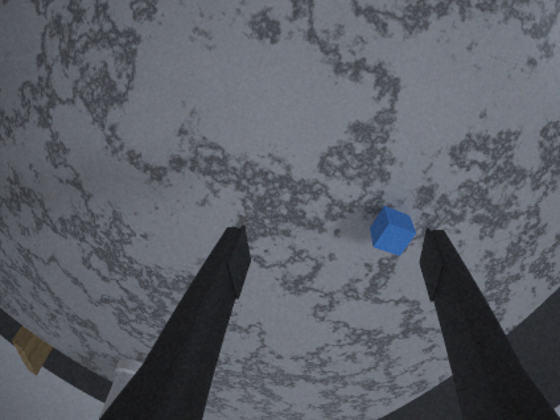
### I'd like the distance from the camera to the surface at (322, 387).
About 14.3 inches from the camera.

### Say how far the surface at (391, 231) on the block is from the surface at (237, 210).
It comes to 4.2 inches.

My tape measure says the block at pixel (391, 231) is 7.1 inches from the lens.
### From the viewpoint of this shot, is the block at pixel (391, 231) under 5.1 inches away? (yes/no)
No.

